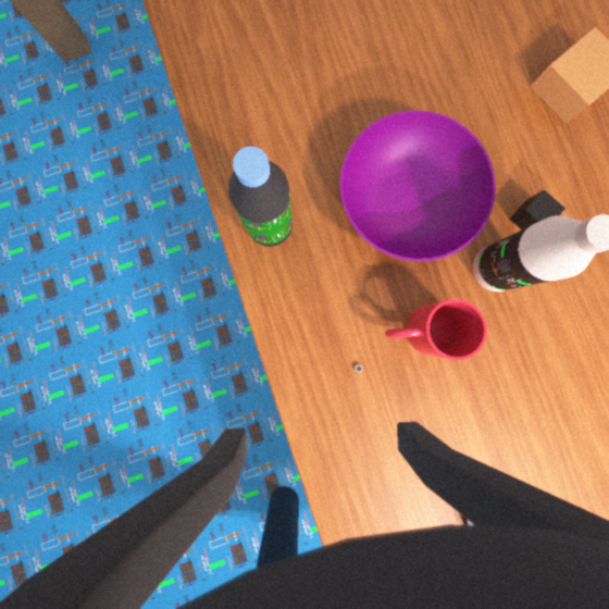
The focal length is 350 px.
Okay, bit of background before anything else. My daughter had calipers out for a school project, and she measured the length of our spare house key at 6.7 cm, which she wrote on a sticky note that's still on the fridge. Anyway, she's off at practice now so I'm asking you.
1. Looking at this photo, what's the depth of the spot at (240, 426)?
Measured from the camera, the spot at (240, 426) is 107.3 cm away.
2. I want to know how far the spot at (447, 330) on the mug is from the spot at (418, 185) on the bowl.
The 3D distance between the spot at (447, 330) on the mug and the spot at (418, 185) on the bowl comes to 19.3 cm.
